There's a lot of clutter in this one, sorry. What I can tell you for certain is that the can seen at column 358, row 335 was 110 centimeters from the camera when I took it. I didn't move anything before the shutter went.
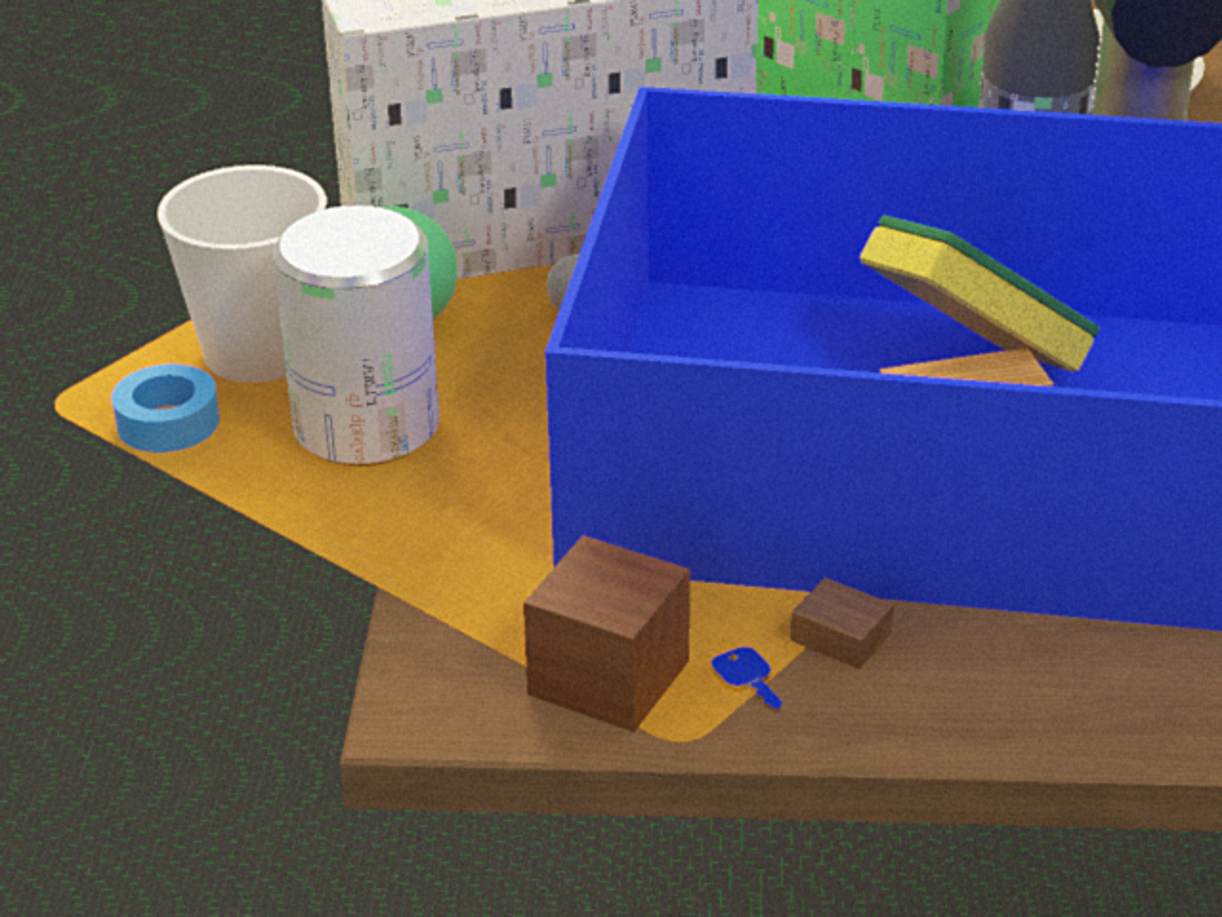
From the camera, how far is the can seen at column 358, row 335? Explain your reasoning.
Depth: about 110.0 cm (your figure)
No estimate is needed, so the answer is 110.0 cm.
